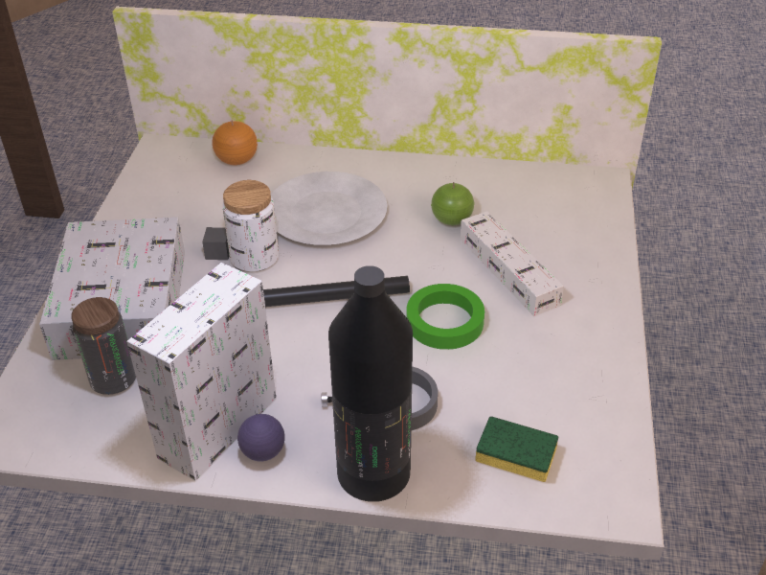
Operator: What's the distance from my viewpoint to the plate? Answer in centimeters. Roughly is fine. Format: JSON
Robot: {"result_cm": 154}
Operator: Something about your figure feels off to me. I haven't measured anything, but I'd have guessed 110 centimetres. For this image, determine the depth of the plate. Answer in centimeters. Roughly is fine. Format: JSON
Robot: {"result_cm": 154}
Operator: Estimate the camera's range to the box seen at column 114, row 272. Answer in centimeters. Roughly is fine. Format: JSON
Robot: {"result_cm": 133}
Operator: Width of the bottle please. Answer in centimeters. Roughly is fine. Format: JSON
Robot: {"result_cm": 8}
